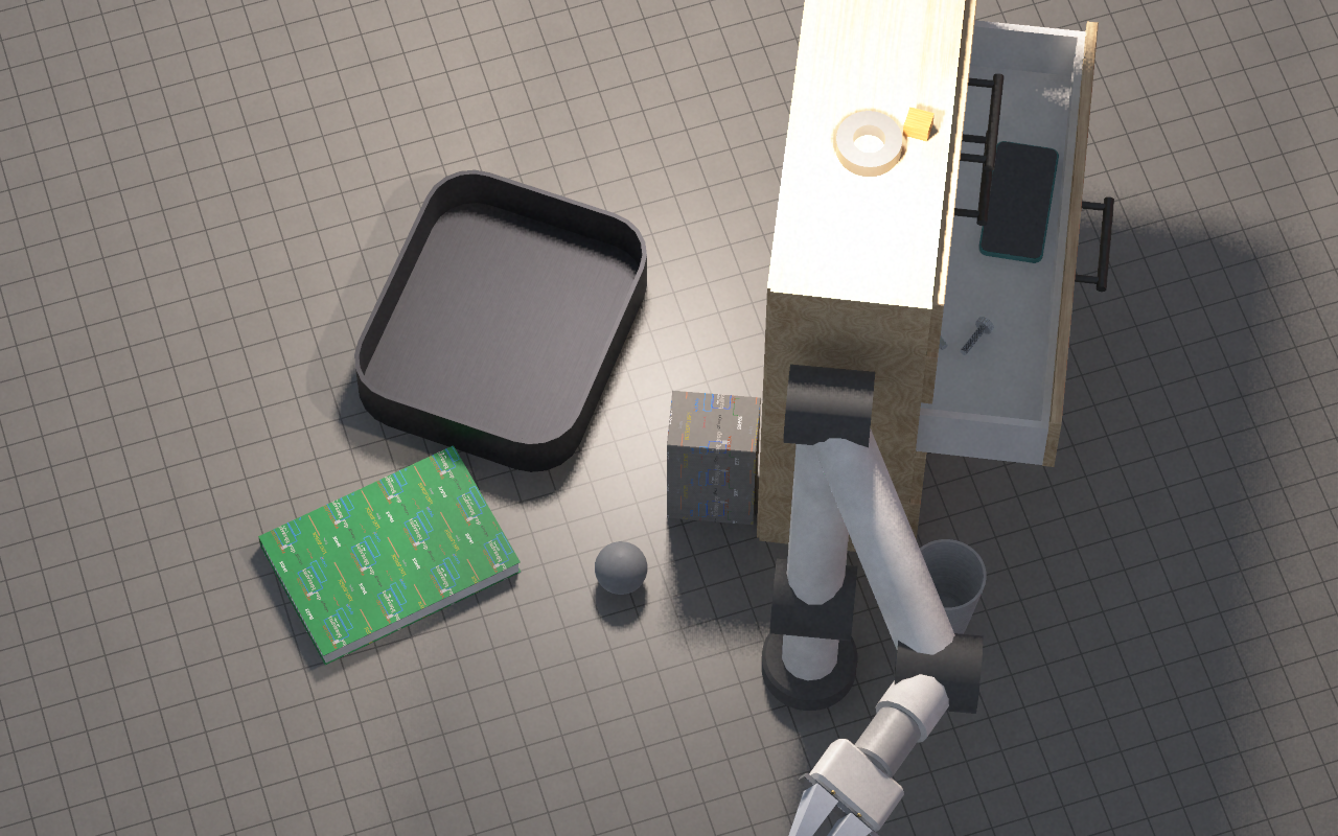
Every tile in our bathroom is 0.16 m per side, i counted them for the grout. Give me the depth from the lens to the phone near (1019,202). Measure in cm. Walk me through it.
Physical size ≈ 6.4 cm
Edges: (990, 197), (1050, 207)
Size in the image = √((1050 - 990)² + (207 - 197)²) = 61 px
Focal length ≈ 4230 px
Distance = focal length × physical size / size in the image = 4230 × 6.4 / 61 = 443.8 cm
